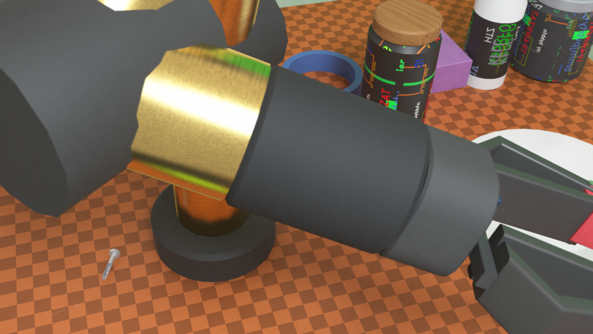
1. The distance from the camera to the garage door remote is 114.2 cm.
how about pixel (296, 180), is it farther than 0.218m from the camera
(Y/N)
Y.
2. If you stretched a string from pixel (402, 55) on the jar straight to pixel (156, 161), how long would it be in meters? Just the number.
0.372
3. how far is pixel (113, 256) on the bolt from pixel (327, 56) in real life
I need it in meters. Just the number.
0.349
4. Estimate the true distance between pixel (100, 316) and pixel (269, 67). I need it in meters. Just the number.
0.33
